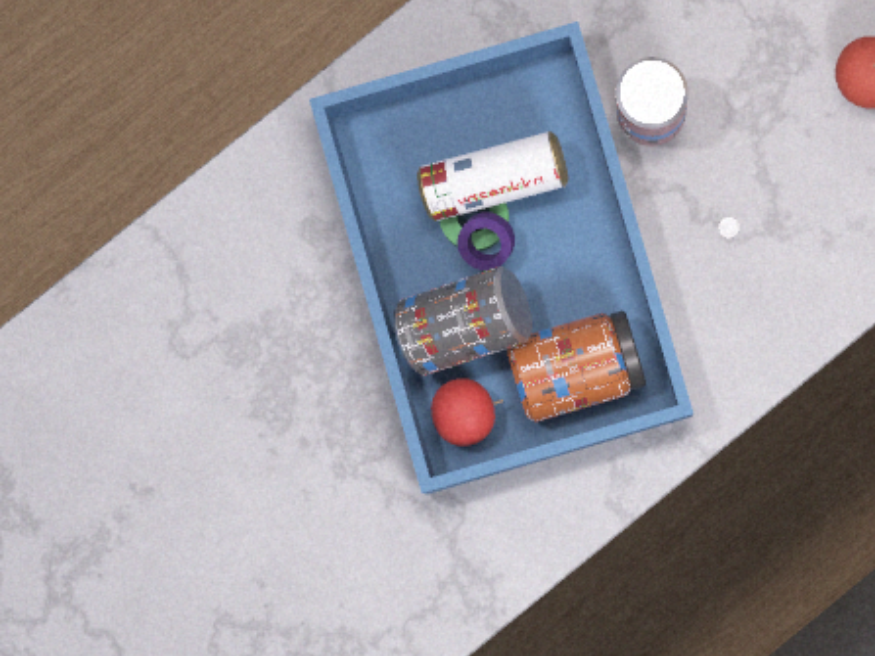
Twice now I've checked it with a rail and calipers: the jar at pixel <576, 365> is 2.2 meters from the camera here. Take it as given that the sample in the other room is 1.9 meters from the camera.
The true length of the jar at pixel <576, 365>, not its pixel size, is 0.1 meters.
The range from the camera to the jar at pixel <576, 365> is 2.2 meters.
